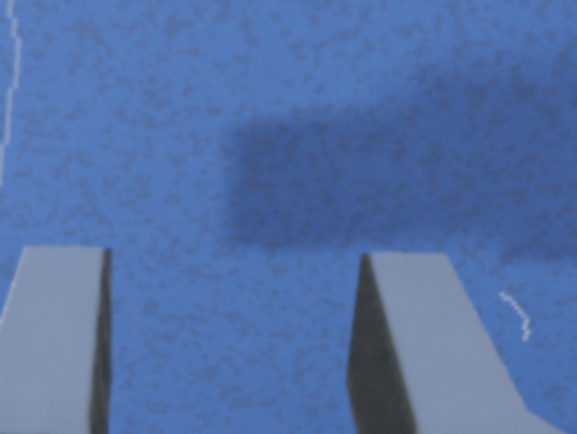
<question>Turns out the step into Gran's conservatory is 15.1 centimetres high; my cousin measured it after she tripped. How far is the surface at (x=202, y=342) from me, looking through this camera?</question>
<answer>In camera coordinates, the surface at (x=202, y=342) has a depth of 16.9 centimetres.</answer>
